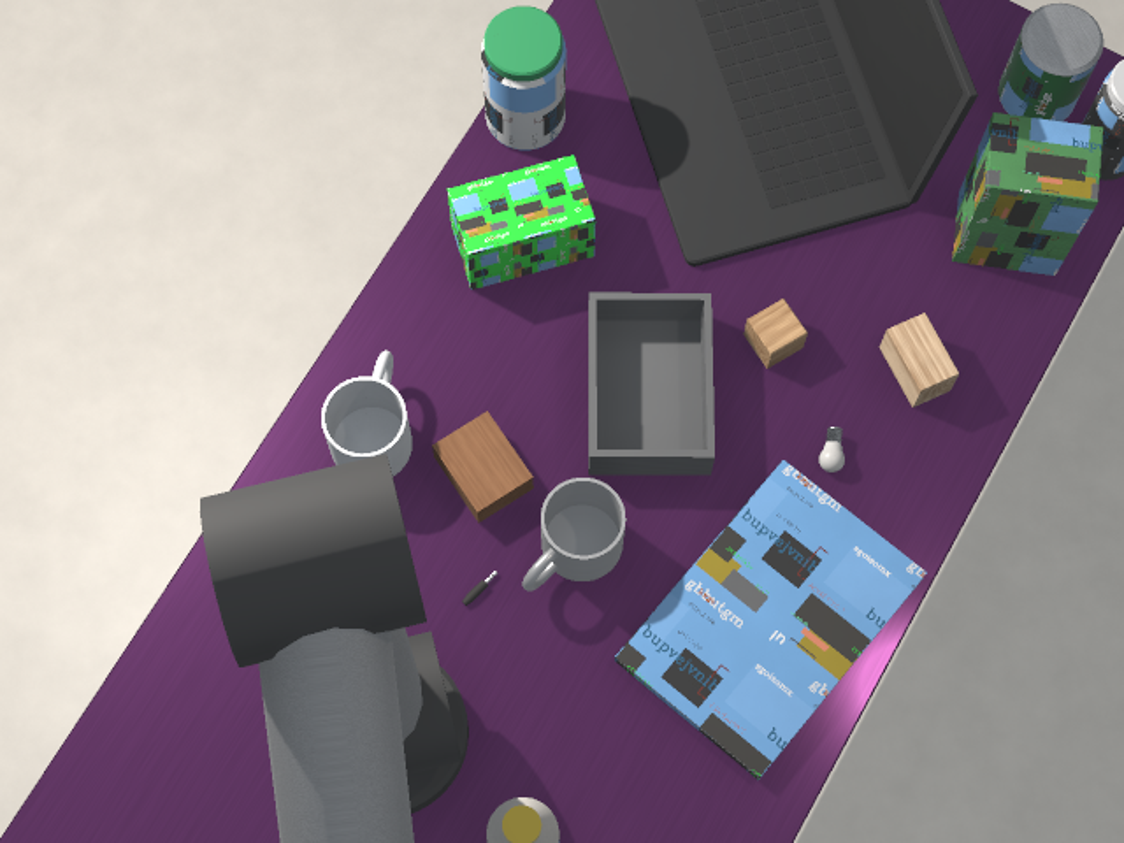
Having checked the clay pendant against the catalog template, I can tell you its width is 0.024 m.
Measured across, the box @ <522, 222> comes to 0.12 m.
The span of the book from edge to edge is 0.16 m.
